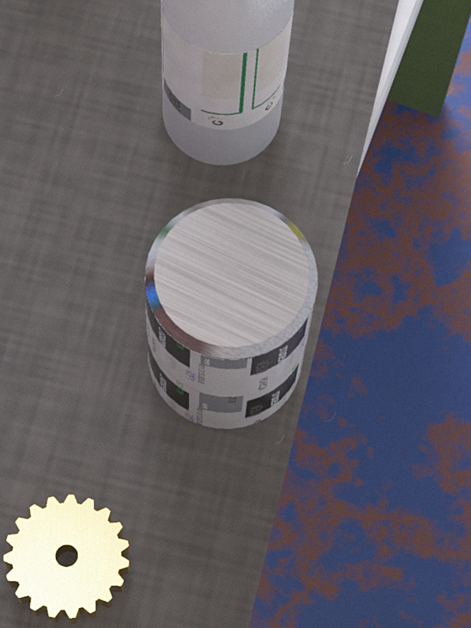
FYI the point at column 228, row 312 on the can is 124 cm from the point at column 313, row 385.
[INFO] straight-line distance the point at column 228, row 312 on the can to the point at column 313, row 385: 124 cm
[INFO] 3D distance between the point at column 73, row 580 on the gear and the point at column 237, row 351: 18 cm
